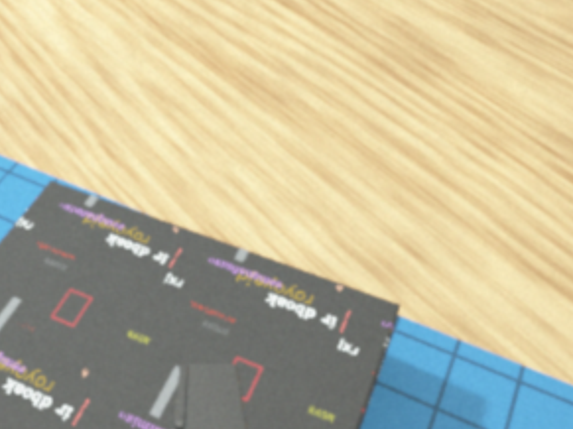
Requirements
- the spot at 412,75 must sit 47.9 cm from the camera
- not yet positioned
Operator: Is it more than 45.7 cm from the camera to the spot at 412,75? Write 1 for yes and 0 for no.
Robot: 0
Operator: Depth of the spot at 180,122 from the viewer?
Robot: 35.7 cm.
